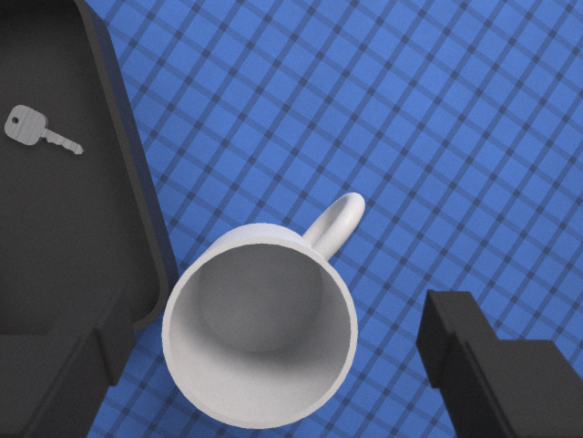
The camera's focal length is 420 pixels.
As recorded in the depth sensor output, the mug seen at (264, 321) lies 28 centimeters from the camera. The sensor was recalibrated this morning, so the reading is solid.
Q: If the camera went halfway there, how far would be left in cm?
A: 14 centimeters
